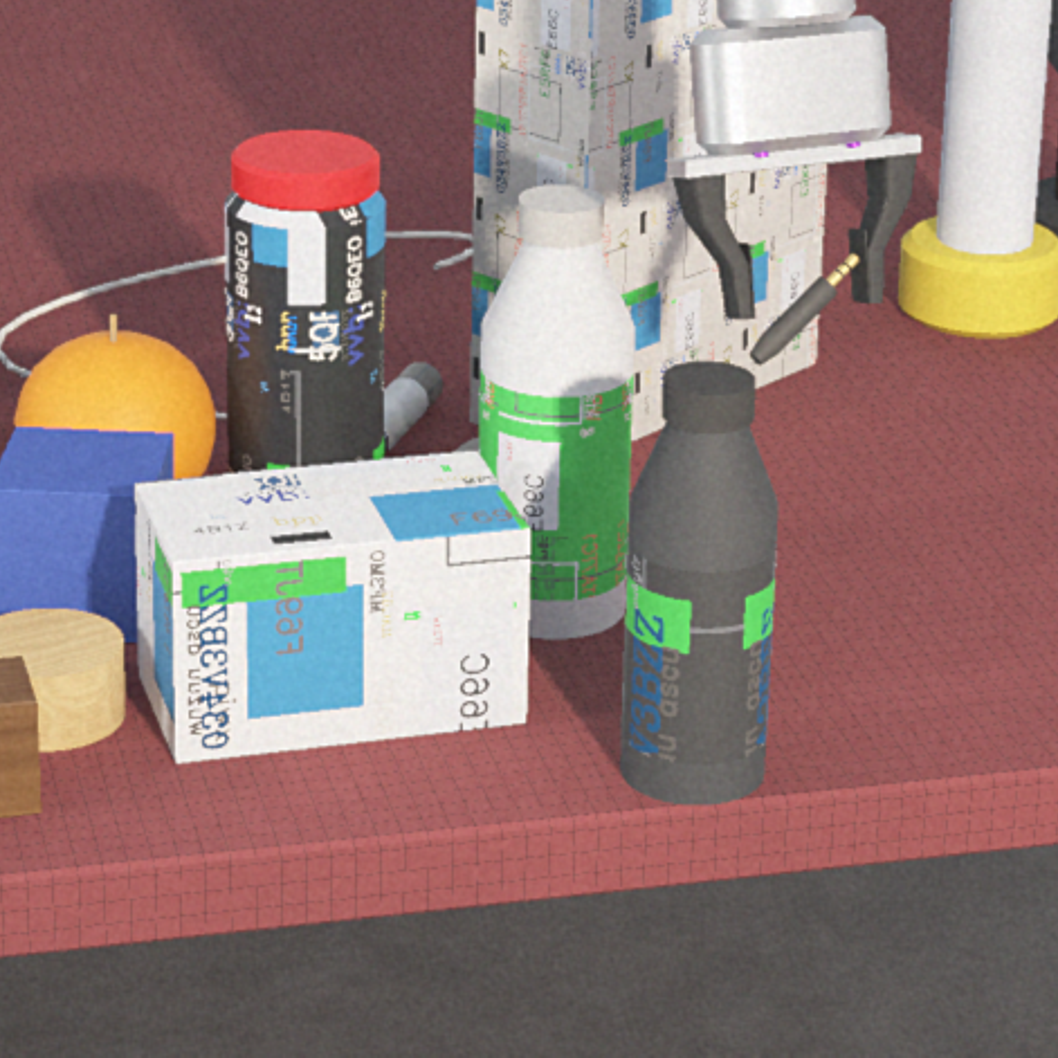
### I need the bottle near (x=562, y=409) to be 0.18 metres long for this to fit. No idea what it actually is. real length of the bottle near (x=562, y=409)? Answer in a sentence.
The overall length of the bottle near (x=562, y=409) works out to 0.16 metres.

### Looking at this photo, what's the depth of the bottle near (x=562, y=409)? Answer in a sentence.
Along the camera's viewing axis, the bottle near (x=562, y=409) is 1.28 metres out.

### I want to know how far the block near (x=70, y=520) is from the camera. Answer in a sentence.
The camera is separated from the block near (x=70, y=520) by 1.29 metres.

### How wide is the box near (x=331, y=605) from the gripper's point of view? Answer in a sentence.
The box near (x=331, y=605) has a width of 0.13 metres.

